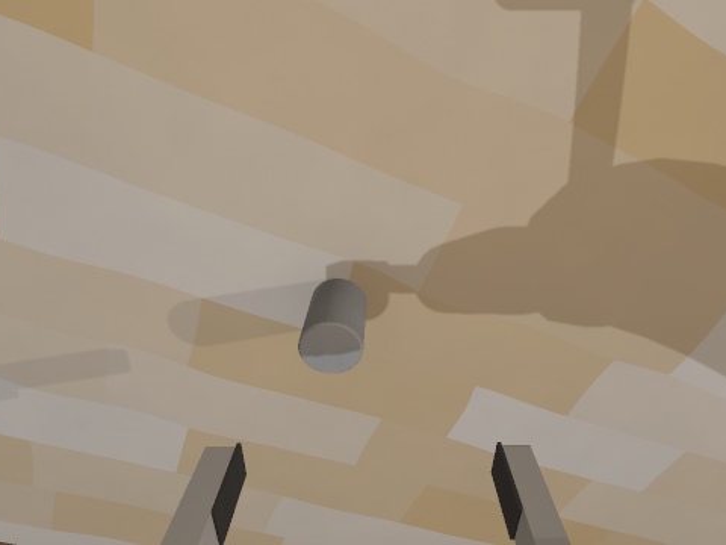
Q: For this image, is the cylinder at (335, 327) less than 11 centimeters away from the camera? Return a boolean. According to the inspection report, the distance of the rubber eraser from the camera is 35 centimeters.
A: false
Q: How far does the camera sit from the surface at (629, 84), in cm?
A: approx. 15 centimeters
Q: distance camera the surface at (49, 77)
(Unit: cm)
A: approx. 16.2 centimeters
